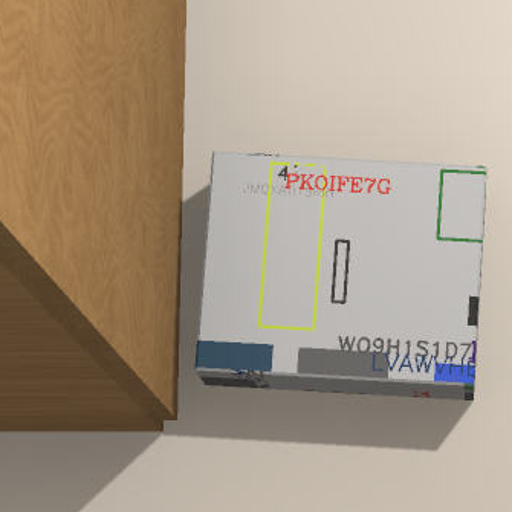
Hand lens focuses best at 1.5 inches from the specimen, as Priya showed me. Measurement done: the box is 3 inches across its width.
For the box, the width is 3 inches.
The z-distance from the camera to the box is 23 inches.
